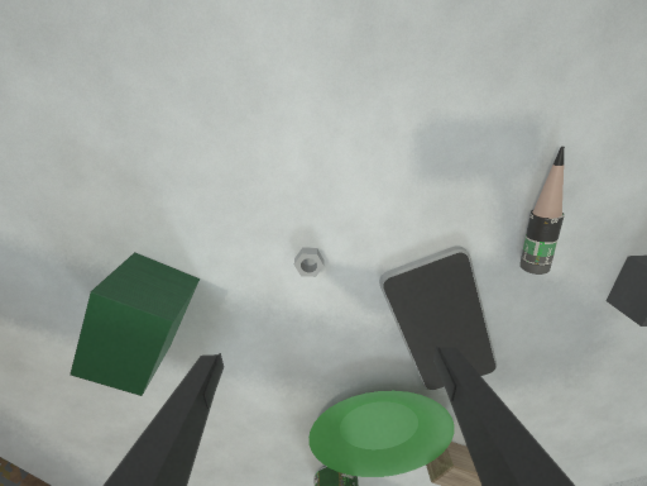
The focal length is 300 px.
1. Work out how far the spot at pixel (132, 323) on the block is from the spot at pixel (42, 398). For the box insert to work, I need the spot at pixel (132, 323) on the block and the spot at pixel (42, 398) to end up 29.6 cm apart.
The distance is about 21.3 cm.
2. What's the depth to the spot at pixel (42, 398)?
That's 29.3 cm.
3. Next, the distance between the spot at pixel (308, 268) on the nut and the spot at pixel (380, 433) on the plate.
Just about 22.6 cm.
